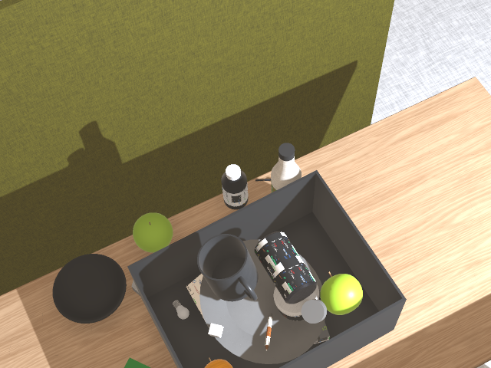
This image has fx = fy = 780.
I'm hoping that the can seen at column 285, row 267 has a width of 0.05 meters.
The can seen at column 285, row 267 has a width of 0.06 meters.
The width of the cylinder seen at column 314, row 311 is 0.04 meters.
